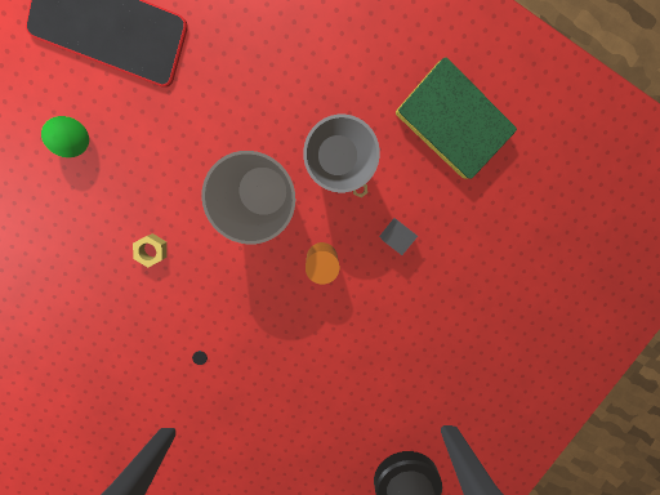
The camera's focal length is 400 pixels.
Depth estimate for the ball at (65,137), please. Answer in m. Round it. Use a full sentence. The ball at (65,137) is at a depth of 0.41 m.
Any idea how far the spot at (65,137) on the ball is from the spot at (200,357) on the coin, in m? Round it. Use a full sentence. The Euclidean distance from the spot at (65,137) on the ball to the spot at (200,357) on the coin measures 0.29 m.
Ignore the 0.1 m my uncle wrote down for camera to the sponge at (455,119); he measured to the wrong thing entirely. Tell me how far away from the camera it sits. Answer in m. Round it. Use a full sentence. The range from the camera to the sponge at (455,119) is 0.43 m.
